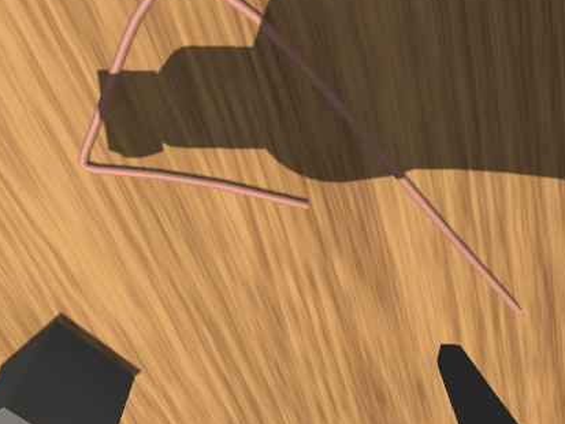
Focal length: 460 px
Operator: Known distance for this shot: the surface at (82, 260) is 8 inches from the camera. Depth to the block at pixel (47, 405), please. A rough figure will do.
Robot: 7 inches.
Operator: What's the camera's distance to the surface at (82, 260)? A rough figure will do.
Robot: 8 inches.
